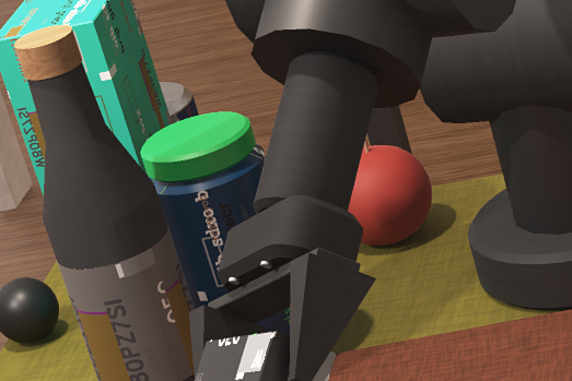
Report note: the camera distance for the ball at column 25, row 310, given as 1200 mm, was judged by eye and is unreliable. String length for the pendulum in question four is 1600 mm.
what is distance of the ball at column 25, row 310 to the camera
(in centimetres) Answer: 146.2 centimeters
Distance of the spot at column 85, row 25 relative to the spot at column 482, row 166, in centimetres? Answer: 273.9 centimeters
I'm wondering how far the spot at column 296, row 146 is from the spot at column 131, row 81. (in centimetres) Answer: 35.3 centimeters
